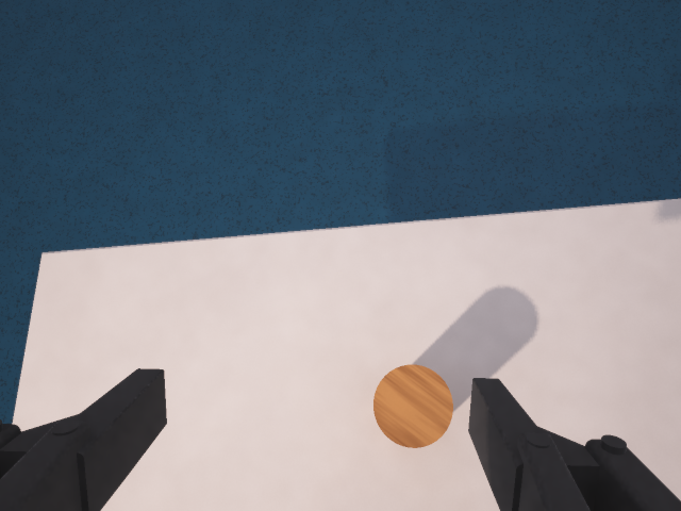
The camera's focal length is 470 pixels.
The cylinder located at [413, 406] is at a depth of 20.6 cm.
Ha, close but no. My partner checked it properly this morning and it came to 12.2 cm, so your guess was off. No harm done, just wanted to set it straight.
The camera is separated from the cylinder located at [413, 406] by 12.2 cm.
